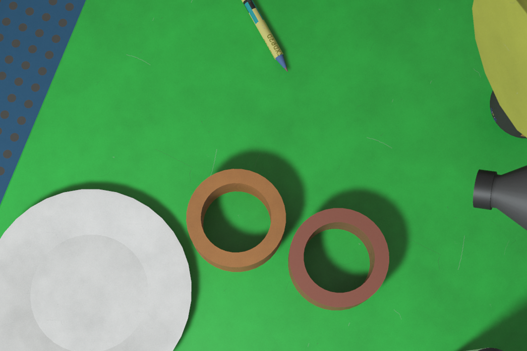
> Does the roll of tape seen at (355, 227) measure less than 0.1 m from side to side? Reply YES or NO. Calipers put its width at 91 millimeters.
YES
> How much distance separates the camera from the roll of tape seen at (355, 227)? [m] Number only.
0.903
